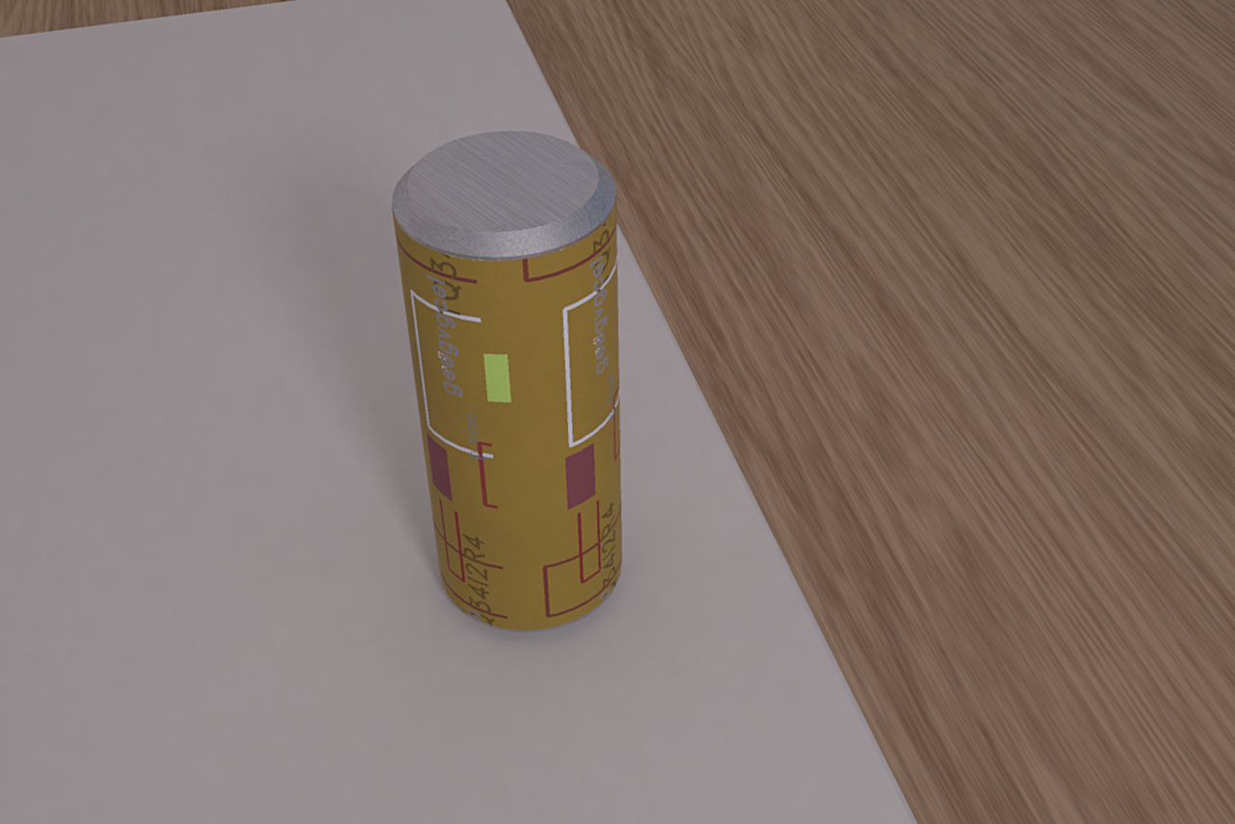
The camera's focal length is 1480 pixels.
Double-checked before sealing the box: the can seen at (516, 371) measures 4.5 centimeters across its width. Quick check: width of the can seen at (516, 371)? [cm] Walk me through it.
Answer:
Real size = 4.5 cm (from the question)
So the width is 4.5 cm.
